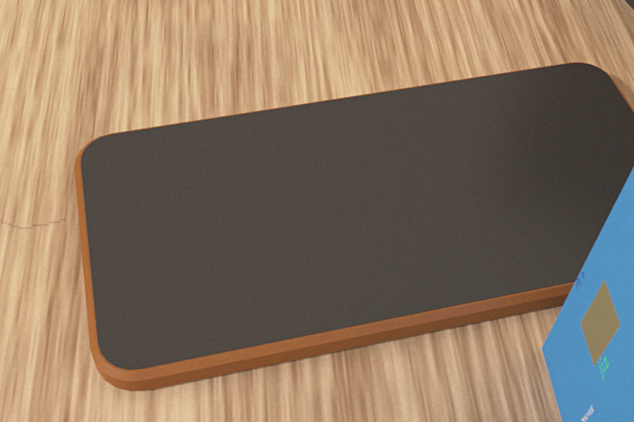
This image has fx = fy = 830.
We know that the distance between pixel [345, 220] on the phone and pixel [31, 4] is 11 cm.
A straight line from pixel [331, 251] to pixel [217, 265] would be 2.3 cm long.
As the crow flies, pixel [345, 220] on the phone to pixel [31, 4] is 11 cm.
